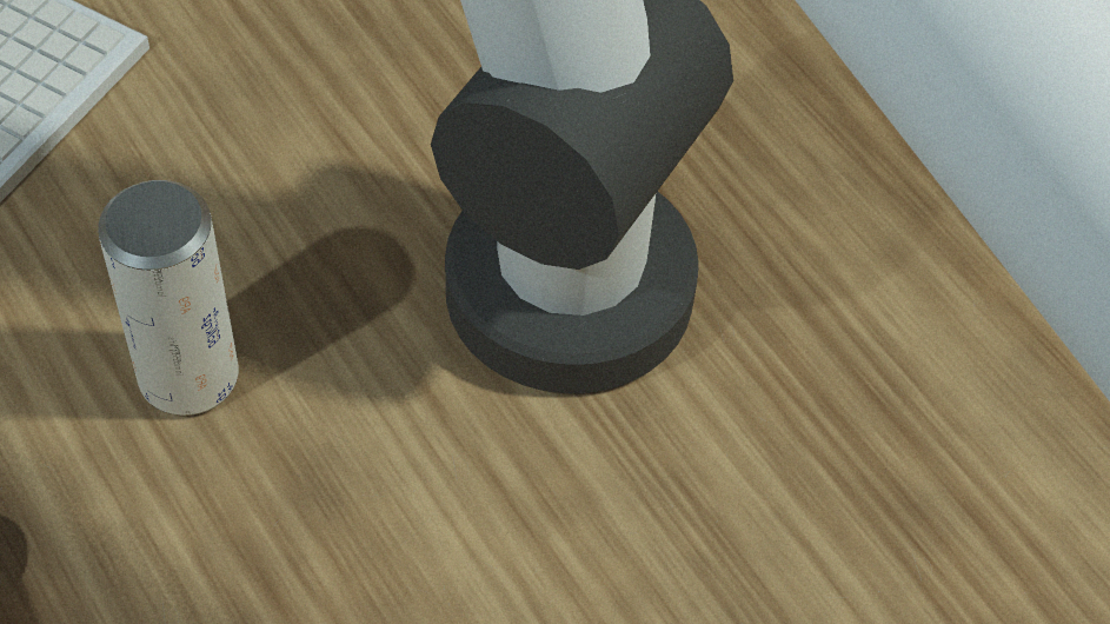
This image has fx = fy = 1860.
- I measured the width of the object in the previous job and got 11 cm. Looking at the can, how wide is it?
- About 5.1 cm
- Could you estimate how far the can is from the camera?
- About 87.5 cm
